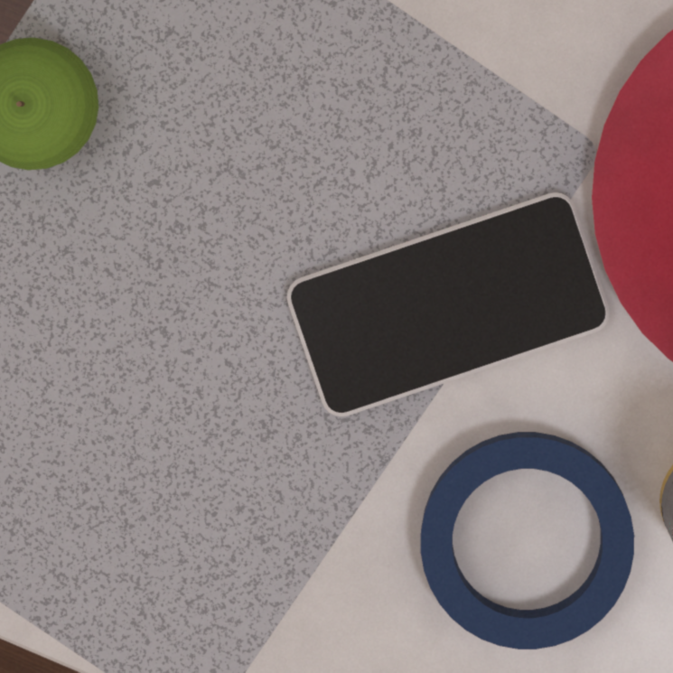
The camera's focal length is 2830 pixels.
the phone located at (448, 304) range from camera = 143 cm
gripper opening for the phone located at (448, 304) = 7 cm
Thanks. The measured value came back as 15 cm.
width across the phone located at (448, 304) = 15 cm
